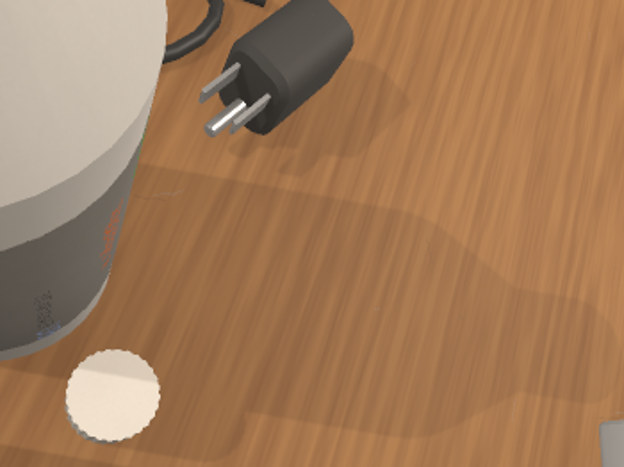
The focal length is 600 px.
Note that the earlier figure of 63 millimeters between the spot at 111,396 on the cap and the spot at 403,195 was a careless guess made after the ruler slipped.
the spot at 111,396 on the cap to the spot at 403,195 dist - 128 millimeters
